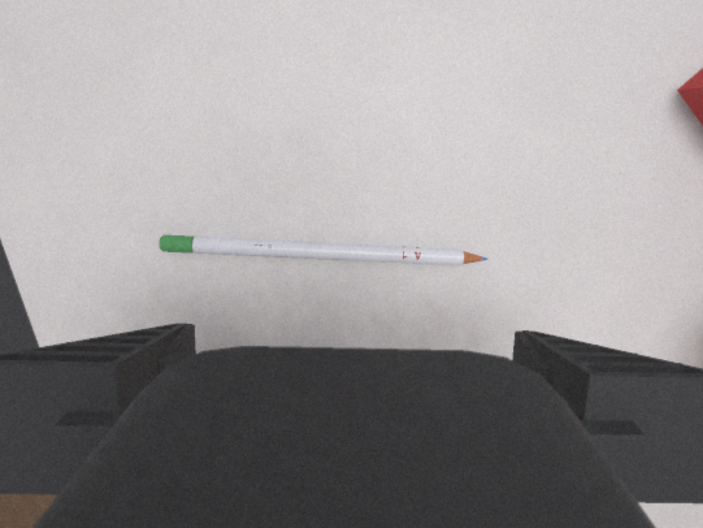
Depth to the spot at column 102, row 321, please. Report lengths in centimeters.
23.8

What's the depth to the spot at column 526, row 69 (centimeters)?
20.9

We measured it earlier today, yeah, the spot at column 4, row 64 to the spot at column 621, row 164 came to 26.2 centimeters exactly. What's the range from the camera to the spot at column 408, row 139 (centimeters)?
21.7

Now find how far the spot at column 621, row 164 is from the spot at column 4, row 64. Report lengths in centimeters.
26.2

